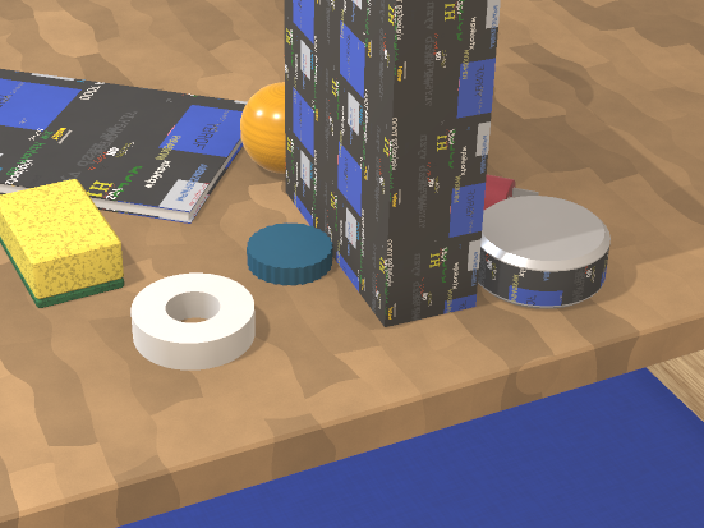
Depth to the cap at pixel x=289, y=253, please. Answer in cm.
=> approx. 89.7 centimetres
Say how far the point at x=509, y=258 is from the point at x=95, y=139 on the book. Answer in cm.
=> approx. 33.4 centimetres
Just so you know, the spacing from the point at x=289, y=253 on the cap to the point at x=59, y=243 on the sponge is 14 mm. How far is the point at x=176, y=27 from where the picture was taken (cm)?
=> approx. 121.4 centimetres
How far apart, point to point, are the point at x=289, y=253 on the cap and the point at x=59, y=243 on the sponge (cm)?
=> It looks closer to 14.1 centimetres, so I'd double-check that 14 mm.
